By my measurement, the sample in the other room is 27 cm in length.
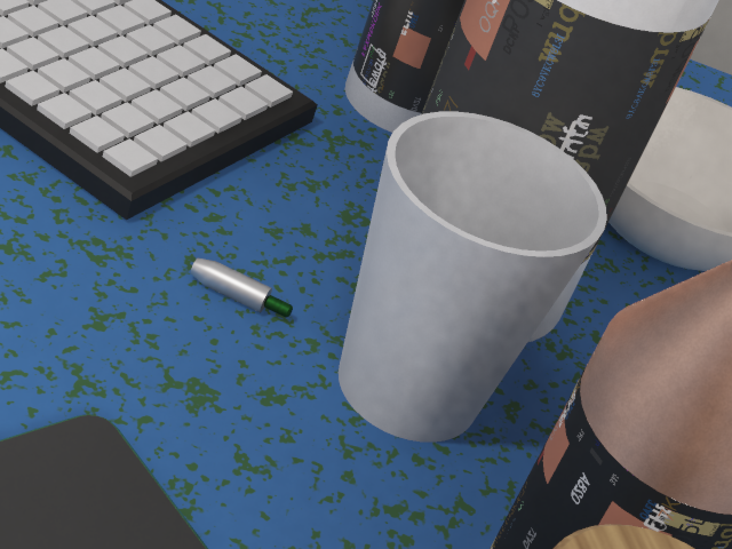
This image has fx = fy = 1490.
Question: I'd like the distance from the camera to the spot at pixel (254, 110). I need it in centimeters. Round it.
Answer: 67 cm

